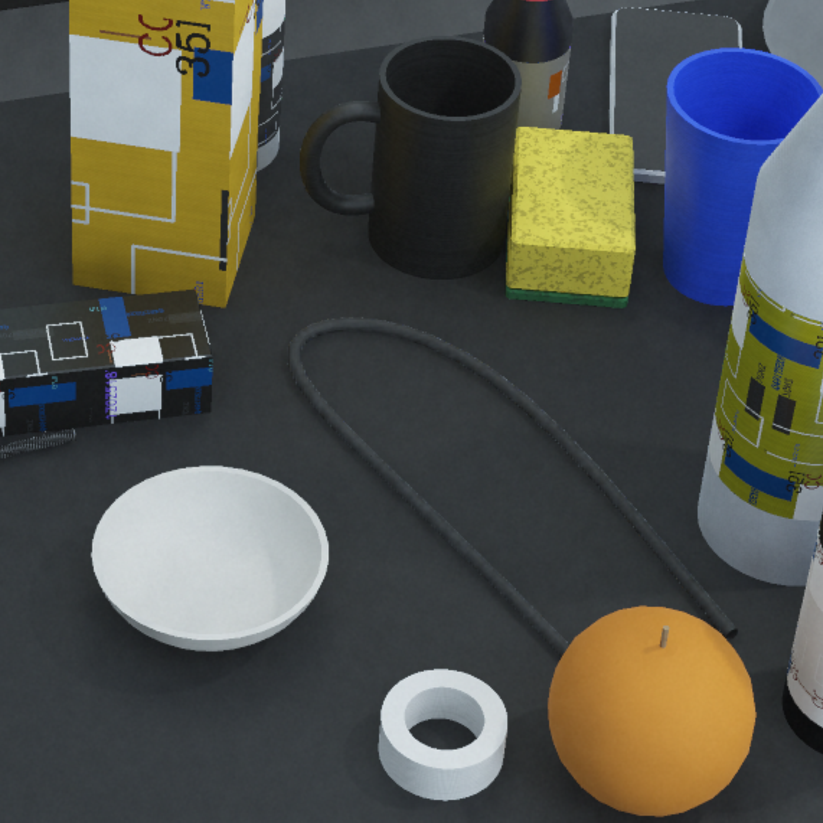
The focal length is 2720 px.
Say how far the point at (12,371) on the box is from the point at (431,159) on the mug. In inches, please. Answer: 8.7 inches.
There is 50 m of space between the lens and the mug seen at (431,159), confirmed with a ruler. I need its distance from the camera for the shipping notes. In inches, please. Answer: That 50 m doesn't fit this picture. I'd estimate 50.2 inches.
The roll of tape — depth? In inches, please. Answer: 41.7 inches.
